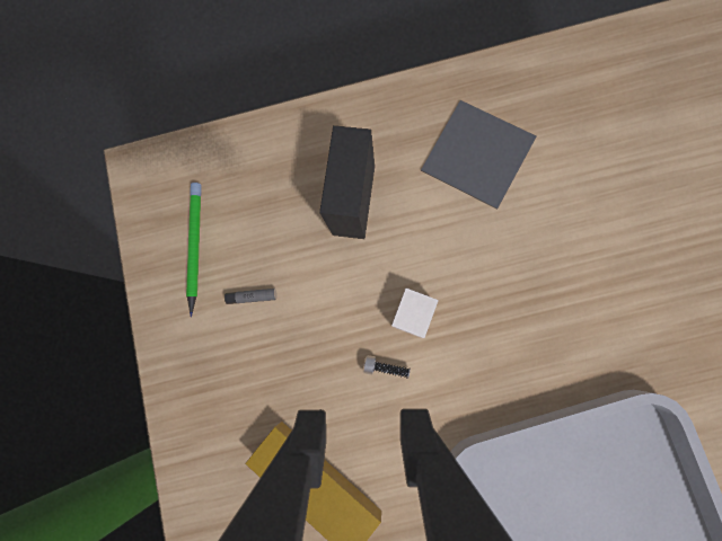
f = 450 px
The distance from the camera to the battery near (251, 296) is 39 centimetres.
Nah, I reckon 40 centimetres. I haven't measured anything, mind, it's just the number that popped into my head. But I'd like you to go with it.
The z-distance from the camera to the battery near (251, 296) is 39 centimetres.
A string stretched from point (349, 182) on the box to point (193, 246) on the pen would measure 16 centimetres.
